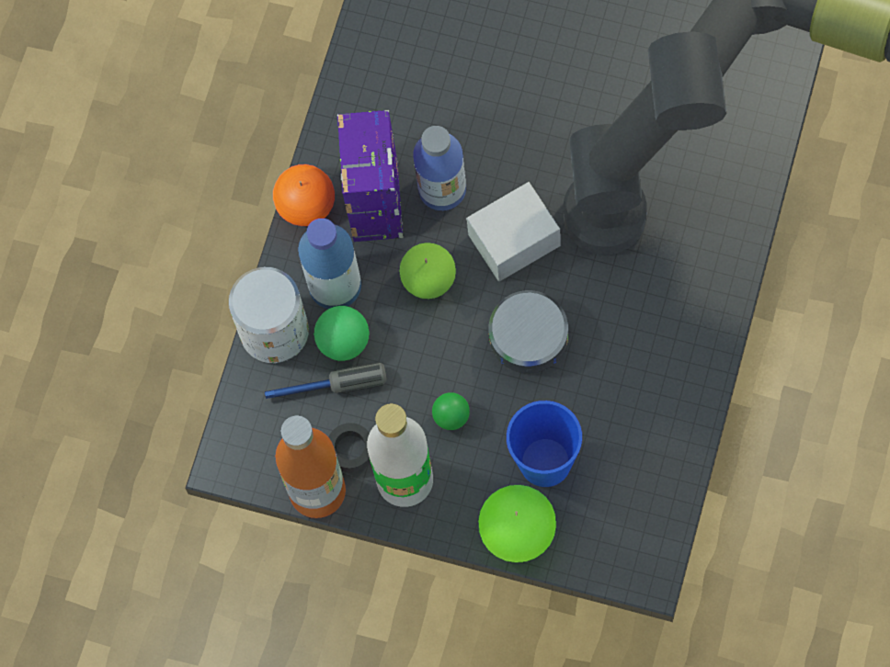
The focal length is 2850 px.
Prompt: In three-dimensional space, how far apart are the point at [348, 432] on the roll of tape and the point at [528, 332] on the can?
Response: around 0.22 metres

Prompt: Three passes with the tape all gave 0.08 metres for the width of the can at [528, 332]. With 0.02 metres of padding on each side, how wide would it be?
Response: 0.12 metres

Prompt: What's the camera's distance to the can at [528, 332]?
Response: around 2.88 metres

